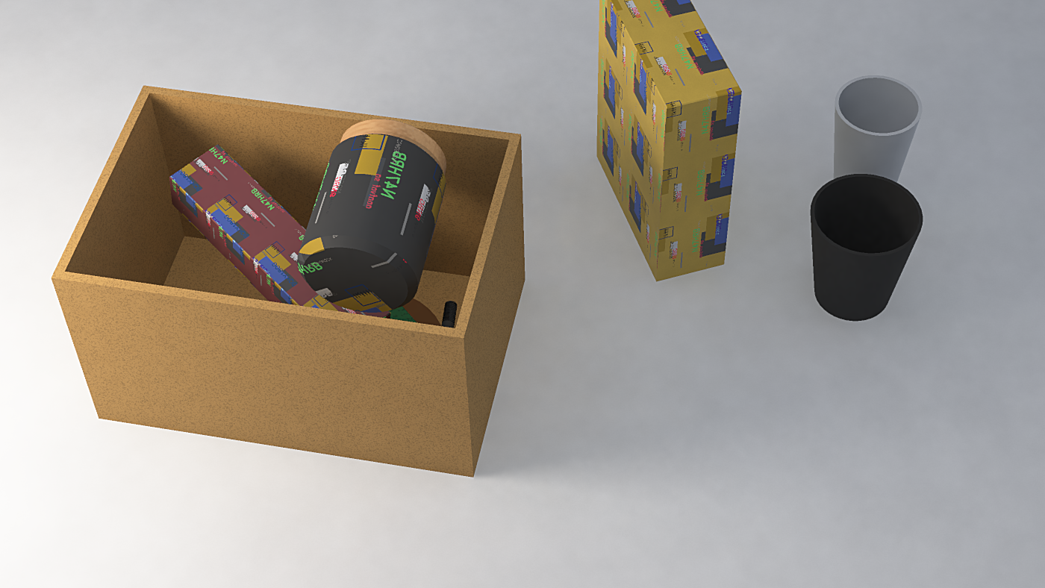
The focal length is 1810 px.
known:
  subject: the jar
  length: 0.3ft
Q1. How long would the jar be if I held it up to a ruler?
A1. 0.3ft

